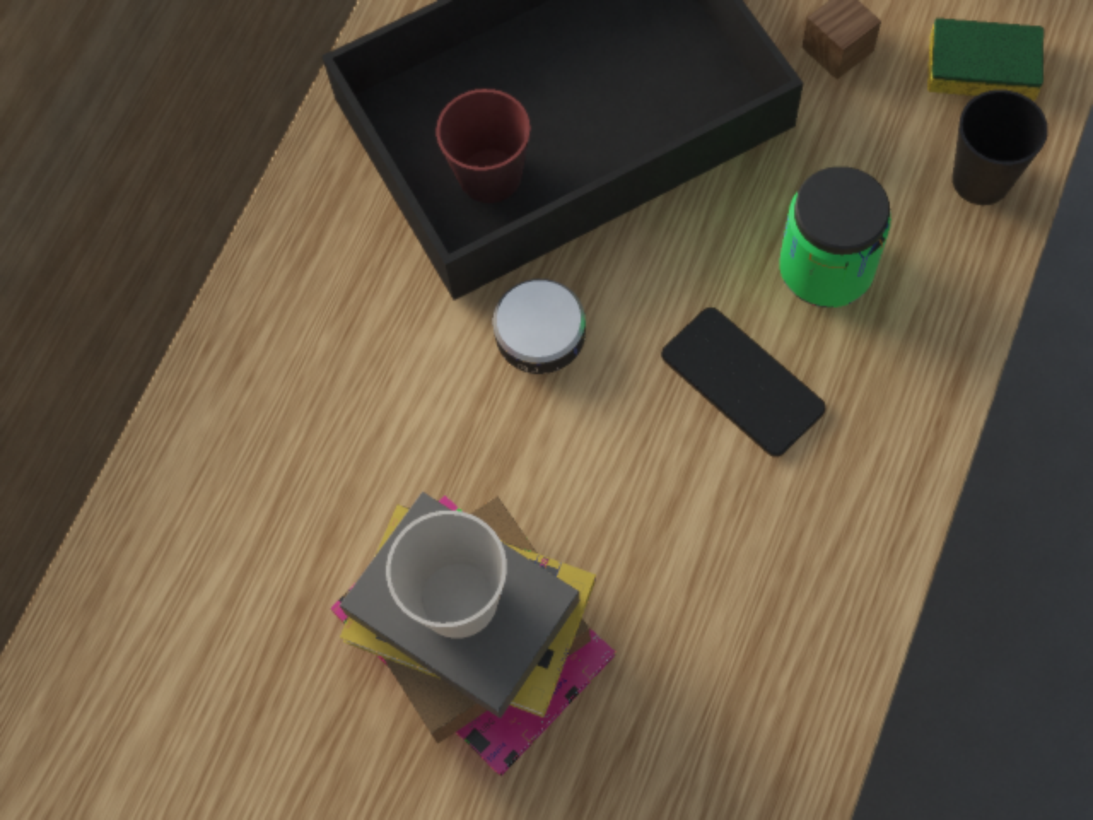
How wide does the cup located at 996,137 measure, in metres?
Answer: Approx. 0.1 m
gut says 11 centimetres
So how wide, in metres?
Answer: Approx. 0.1 m
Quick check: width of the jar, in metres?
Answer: Approx. 0.09 m
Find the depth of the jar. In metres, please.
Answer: Approx. 1.35 m
